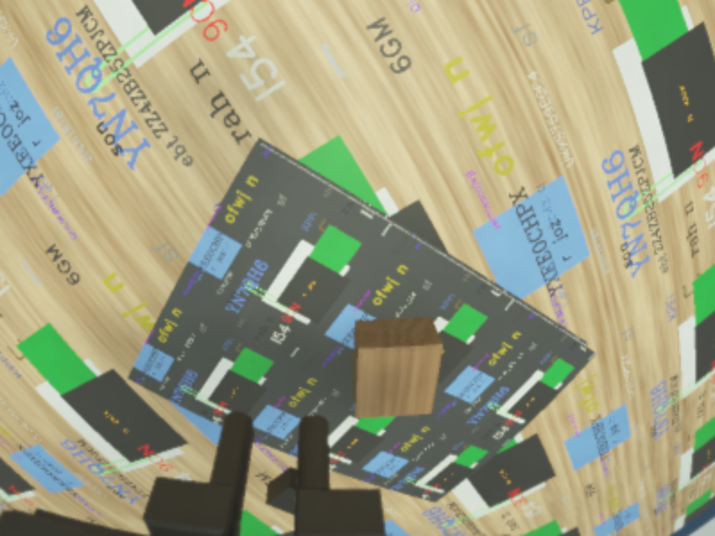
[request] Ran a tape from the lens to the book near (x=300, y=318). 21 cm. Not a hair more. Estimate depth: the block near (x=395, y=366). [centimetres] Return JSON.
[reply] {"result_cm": 19.5}
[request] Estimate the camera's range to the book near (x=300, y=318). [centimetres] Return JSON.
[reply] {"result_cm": 21}
